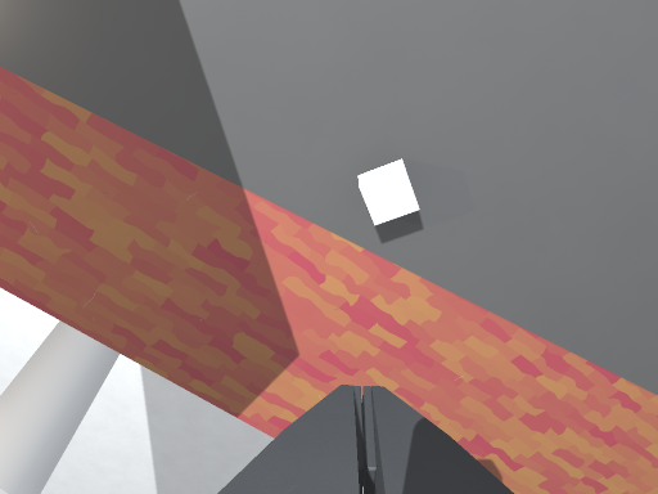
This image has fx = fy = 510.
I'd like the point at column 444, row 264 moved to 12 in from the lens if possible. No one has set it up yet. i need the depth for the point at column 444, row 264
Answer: About 14.3 in.
